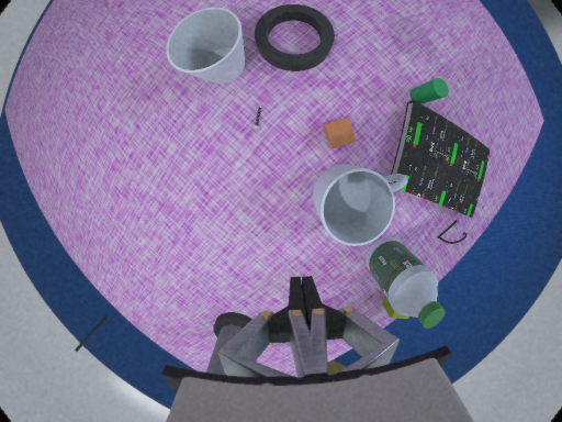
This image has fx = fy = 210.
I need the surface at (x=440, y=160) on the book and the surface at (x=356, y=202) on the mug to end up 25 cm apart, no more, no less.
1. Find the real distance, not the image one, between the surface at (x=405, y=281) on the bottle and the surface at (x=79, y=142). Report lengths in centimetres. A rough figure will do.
61 cm
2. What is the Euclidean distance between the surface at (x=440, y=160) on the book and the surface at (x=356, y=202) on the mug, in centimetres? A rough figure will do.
16 cm
